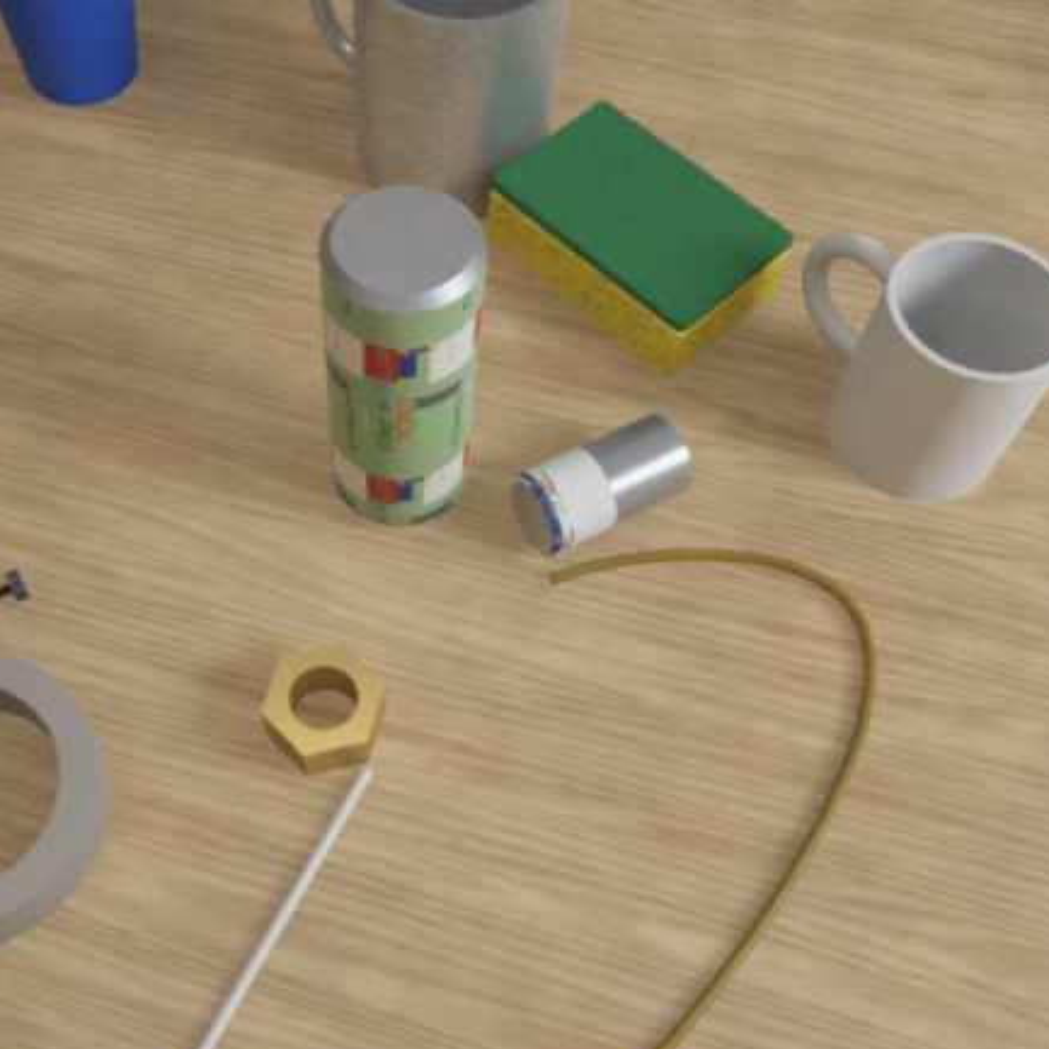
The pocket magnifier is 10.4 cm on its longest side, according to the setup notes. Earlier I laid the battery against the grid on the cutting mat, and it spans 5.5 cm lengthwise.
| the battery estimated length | 5.5 cm |
